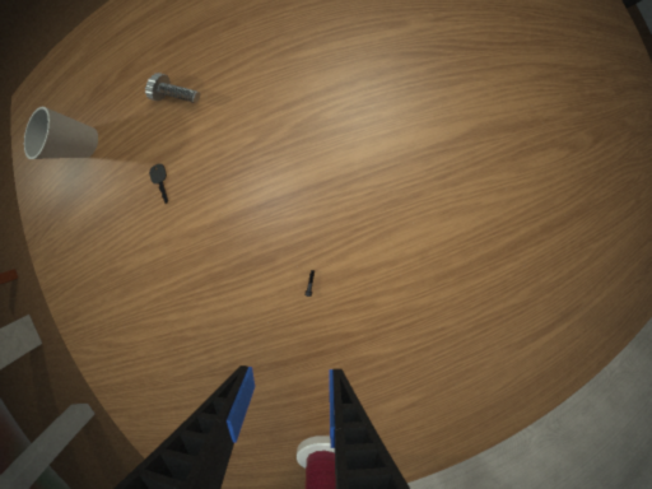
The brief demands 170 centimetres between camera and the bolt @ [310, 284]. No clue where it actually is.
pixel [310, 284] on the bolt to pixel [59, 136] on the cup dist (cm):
38.8
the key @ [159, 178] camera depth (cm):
31.7
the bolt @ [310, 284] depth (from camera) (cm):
33.8
